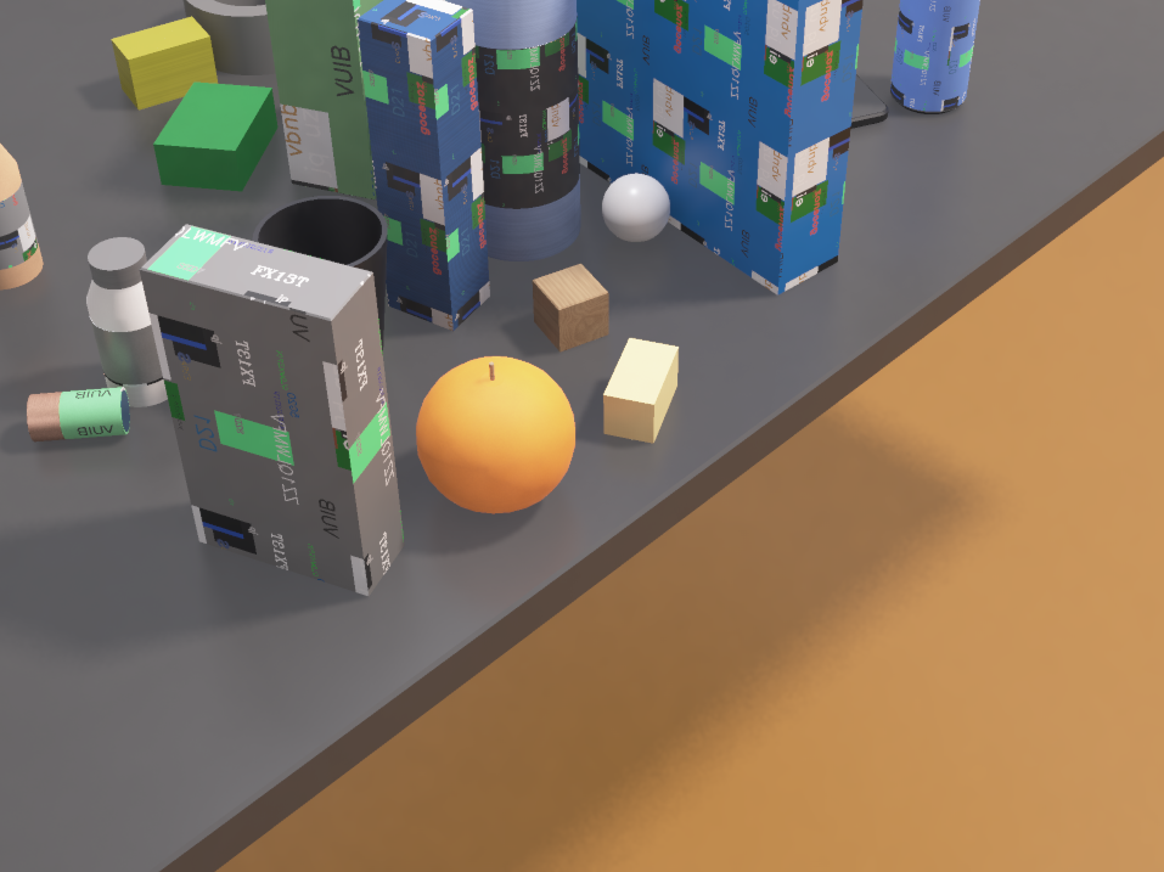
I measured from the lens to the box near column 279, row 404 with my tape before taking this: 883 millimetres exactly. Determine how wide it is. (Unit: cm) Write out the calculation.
Depth = 88.3 cm (from the question)
Endpoints: (173, 421), (387, 397)
Size in the image = sqrt((387 - 173)**2 + (421 - 397)**2) = 215 px
Focal length ~ 1720 px
Real size = depth * size in the image / focal length = 88.3 * 215 / 1720 = 11.0 cm
